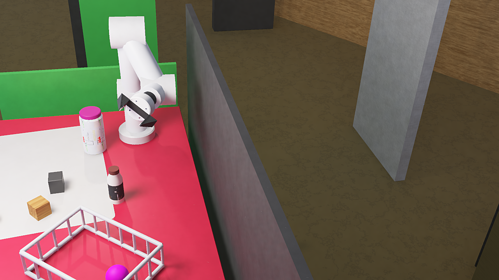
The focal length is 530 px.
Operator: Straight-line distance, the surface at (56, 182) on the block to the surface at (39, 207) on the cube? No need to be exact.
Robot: about 0.1 m
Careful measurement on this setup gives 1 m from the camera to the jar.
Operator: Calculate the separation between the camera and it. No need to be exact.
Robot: 1 m
